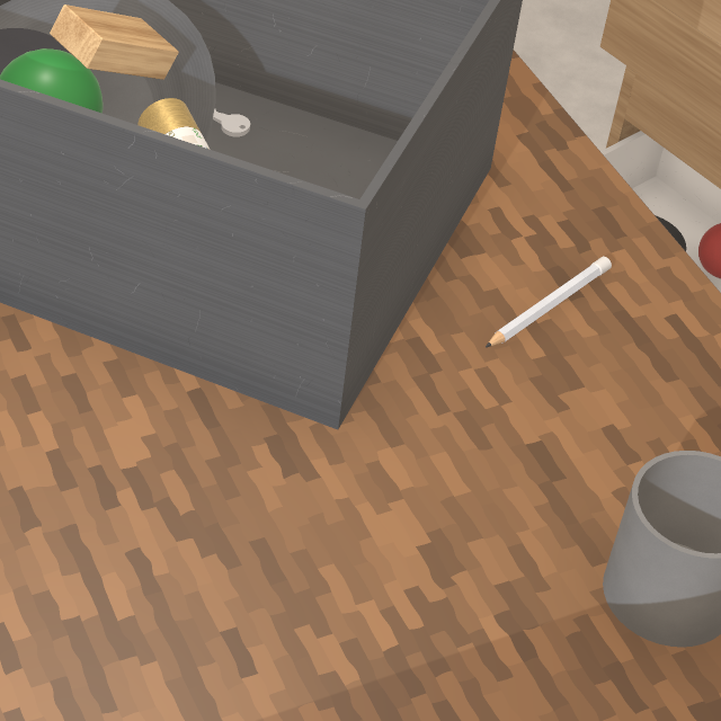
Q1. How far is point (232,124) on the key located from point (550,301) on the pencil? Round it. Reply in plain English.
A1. About 25cm apart.

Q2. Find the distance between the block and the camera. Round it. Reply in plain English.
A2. 105cm or so.

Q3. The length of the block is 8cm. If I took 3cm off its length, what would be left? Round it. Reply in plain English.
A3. Going by the figure you gave, it's 5cm.

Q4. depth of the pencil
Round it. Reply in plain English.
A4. 108cm from the camera.

